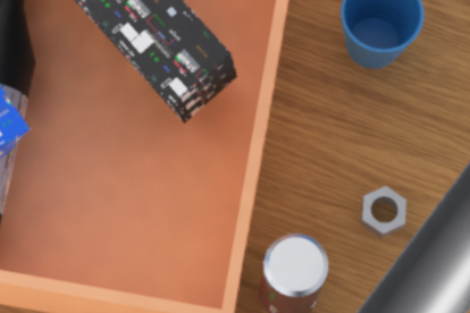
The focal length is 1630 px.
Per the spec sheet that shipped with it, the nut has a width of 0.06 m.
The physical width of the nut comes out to 0.06 m.
